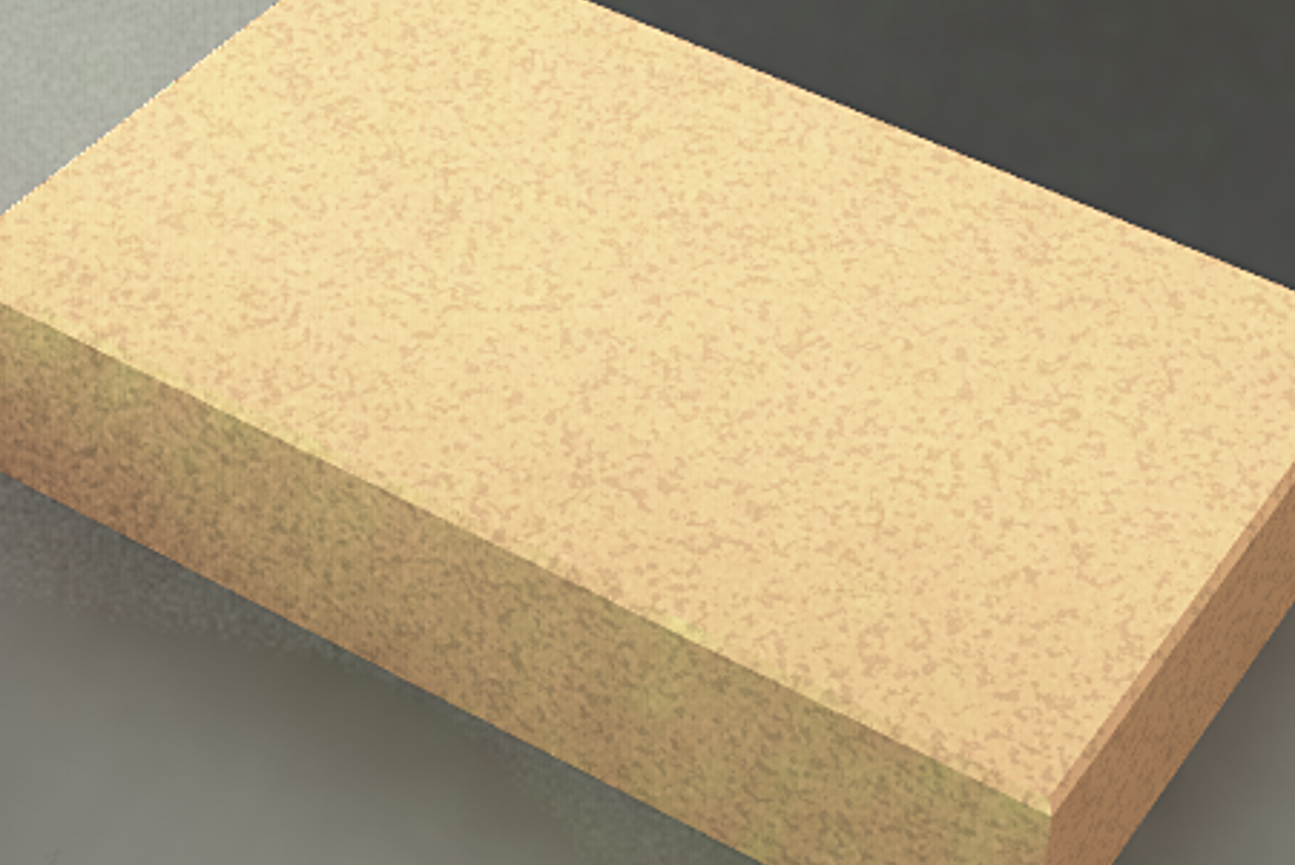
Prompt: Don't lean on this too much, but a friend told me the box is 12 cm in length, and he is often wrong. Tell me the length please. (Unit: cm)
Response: 10.7

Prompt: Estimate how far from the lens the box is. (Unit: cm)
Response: 24.7

